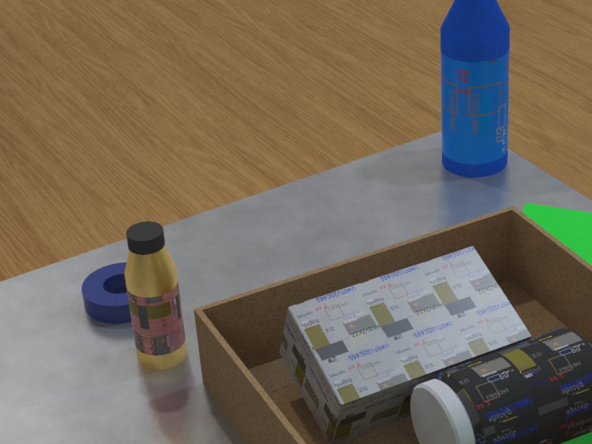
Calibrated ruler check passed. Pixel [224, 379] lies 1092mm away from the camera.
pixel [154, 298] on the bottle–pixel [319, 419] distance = 174mm
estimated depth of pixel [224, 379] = 1092mm
